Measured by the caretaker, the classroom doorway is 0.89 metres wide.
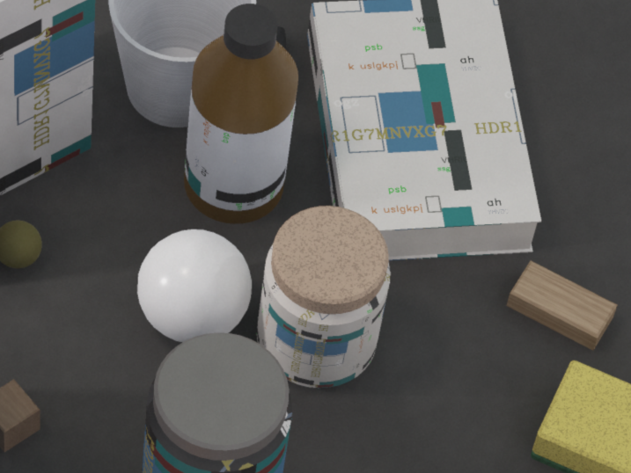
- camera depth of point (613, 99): 1.74 metres
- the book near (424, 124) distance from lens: 1.67 metres
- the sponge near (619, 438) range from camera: 1.57 metres
